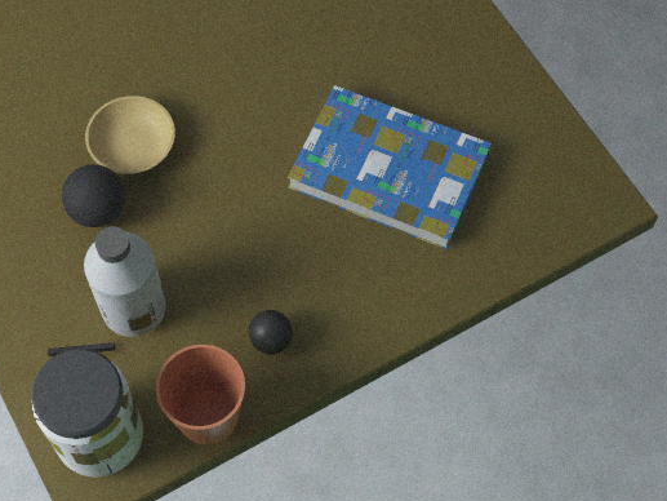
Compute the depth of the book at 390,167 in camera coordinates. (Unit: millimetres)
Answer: 1315 mm
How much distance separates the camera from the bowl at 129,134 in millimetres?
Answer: 1350 mm
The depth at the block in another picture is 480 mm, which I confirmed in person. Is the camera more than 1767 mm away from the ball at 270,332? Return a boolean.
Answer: false
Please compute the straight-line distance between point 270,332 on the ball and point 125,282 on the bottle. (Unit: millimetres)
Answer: 149 mm
